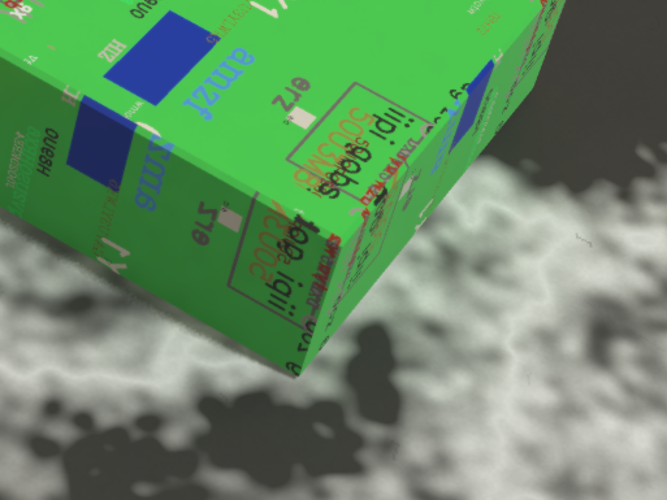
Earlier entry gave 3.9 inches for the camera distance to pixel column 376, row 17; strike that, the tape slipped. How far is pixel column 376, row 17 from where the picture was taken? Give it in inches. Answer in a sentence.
The camera sees pixel column 376, row 17 at a depth of 18 inches.
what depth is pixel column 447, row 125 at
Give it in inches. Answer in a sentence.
The distance between the lens and pixel column 447, row 125 is 17.6 inches.
